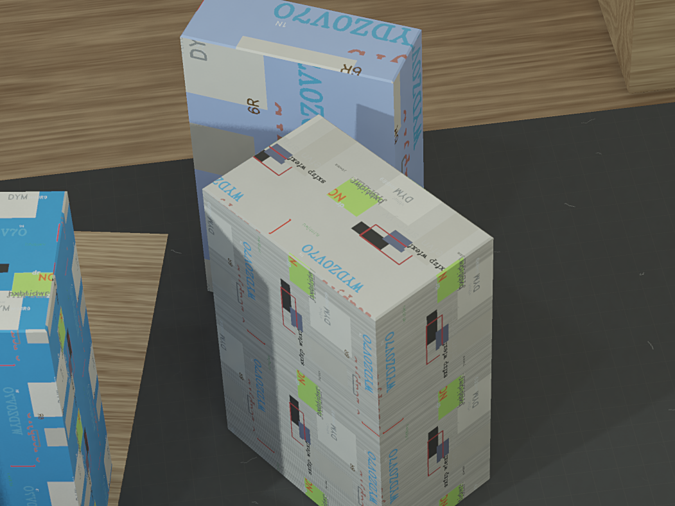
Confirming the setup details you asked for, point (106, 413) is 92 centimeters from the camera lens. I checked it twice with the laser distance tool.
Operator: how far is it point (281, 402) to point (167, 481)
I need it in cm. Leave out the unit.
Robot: 6.5
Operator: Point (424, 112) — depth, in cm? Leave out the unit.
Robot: 185.2
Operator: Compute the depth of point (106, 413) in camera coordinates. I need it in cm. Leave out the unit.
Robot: 92
